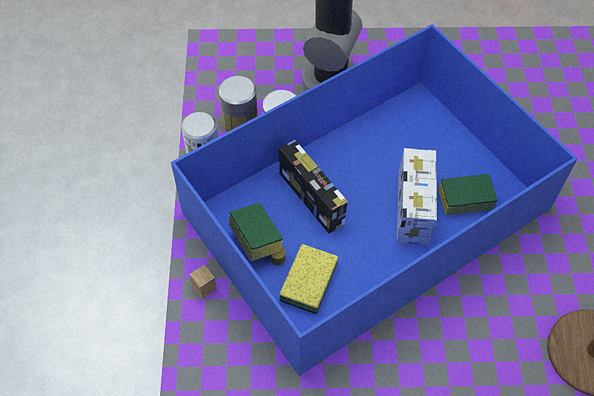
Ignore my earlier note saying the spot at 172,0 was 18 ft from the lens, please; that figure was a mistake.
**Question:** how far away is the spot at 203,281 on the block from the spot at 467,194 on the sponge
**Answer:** 1.7 ft

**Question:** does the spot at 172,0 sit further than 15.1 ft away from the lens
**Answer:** no

